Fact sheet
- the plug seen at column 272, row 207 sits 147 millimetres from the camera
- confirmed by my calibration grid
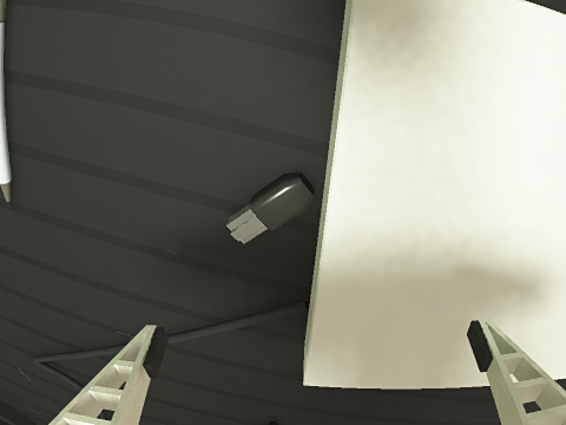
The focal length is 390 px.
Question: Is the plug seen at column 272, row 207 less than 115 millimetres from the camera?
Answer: no

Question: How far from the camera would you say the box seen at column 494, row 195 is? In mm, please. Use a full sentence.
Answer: Measured from the camera, the box seen at column 494, row 195 is 117 millimetres away.

